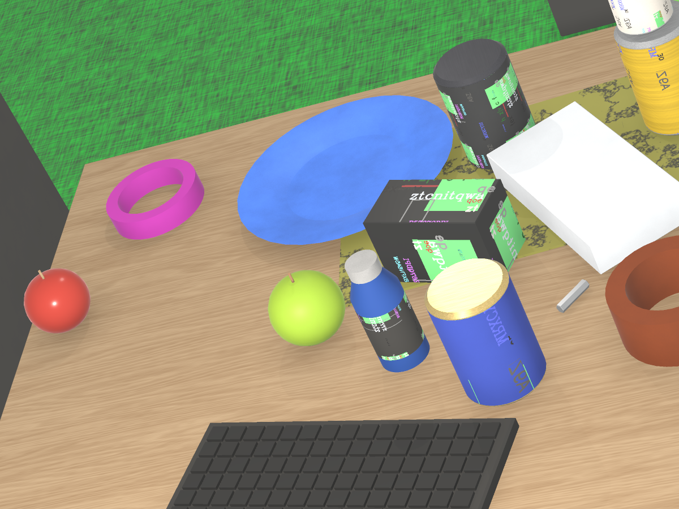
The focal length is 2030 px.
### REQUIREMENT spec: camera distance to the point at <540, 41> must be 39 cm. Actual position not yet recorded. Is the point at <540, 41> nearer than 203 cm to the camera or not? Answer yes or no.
no

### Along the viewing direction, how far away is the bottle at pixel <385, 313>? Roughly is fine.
177 cm

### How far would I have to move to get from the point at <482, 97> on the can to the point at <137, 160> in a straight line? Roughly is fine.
49 cm

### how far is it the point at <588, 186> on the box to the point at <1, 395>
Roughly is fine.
66 cm

